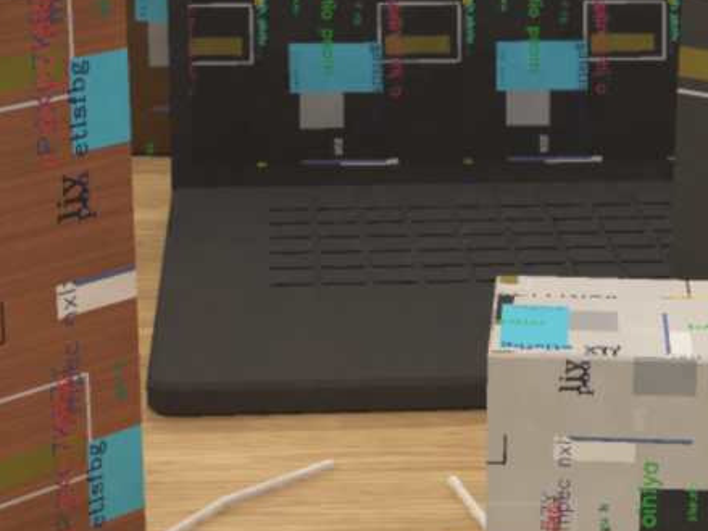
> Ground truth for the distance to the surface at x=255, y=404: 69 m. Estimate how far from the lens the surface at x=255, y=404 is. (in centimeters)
That 69 m doesn't fit this picture. I'd estimate 69.1 cm.
